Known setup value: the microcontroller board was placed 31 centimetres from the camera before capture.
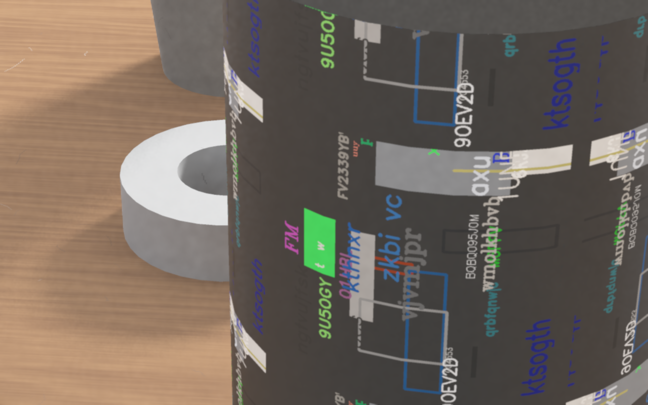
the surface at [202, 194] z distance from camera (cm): 49
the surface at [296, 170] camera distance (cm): 28
